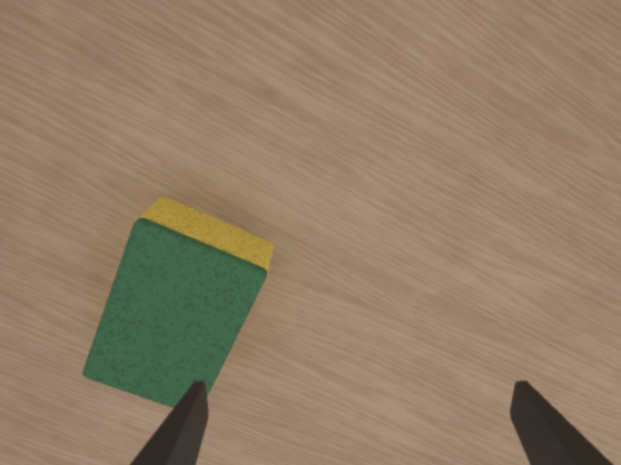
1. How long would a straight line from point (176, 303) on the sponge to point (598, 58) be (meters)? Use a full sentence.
In the real scene, point (176, 303) on the sponge and point (598, 58) are separated by 0.237 m, point to point.
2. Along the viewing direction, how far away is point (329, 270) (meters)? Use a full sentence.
The distance from the camera to point (329, 270) is 0.266 m.
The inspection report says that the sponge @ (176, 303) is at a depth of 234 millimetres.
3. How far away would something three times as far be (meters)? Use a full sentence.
Going by the figure you gave, it's 0.702 m.
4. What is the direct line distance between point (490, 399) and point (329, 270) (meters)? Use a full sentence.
The direct distance between point (490, 399) and point (329, 270) works out to 0.143 m.
